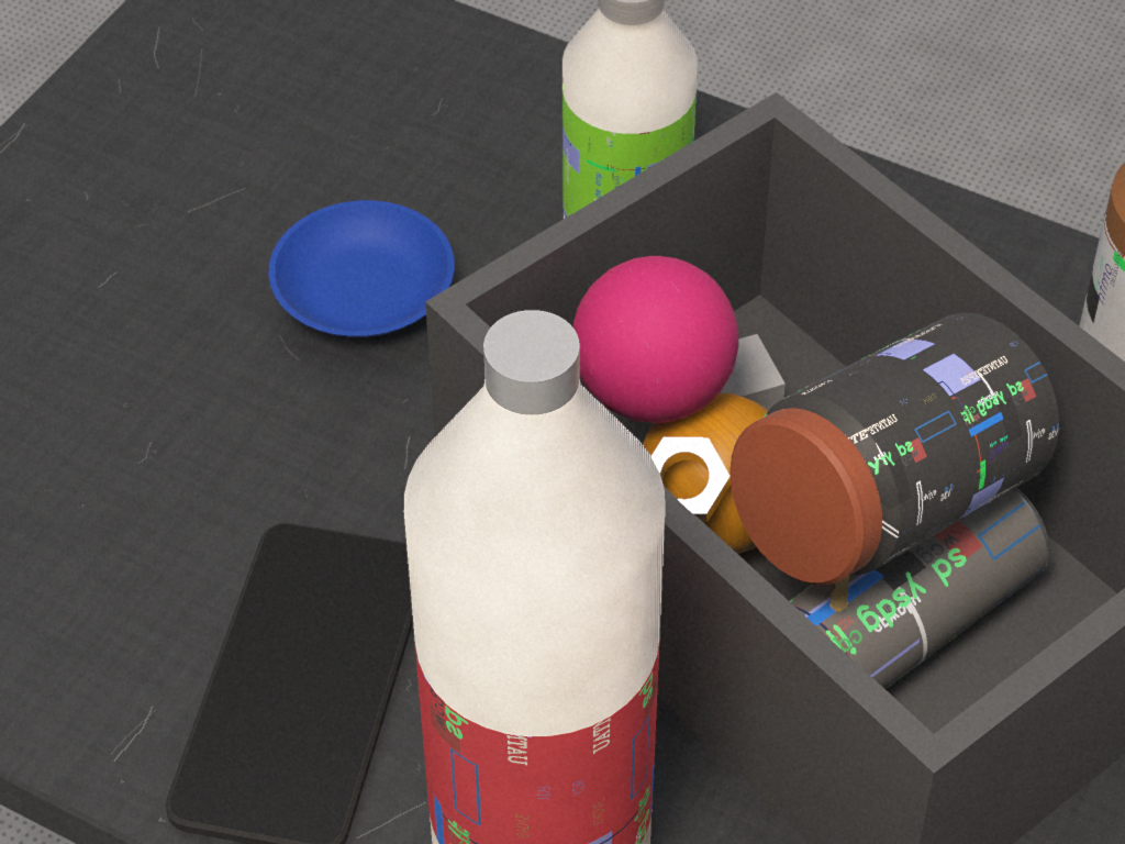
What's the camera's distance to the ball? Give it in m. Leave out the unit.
1.039
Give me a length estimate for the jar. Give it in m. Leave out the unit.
0.139
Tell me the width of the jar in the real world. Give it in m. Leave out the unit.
0.075
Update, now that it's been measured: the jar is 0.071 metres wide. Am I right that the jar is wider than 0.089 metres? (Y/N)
N.
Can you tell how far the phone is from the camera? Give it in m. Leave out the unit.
1.008
